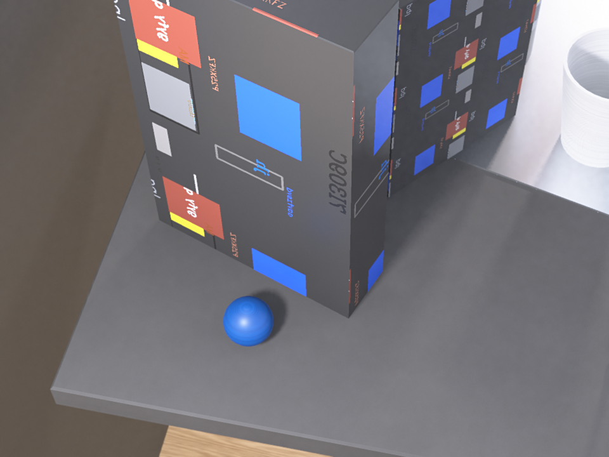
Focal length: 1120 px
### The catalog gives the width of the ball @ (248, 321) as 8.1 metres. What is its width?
I think there's been a mix-up: it looks like 0.038 metres, not 8.1 metres.

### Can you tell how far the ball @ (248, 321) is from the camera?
0.866 metres

